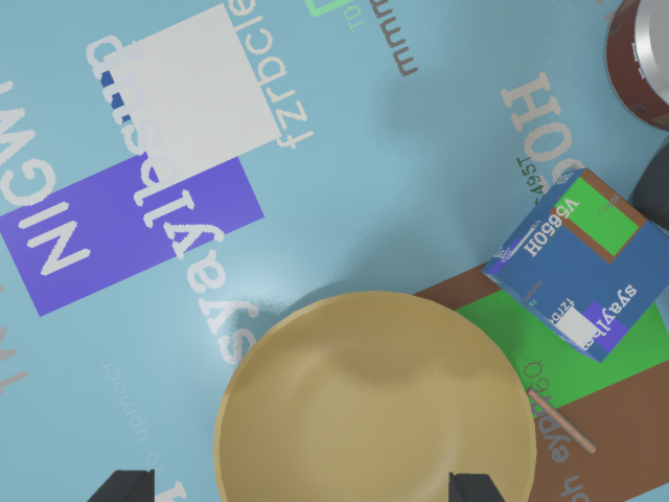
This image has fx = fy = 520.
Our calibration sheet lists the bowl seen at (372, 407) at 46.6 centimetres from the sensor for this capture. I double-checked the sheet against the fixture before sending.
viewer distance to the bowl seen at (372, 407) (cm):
46.6
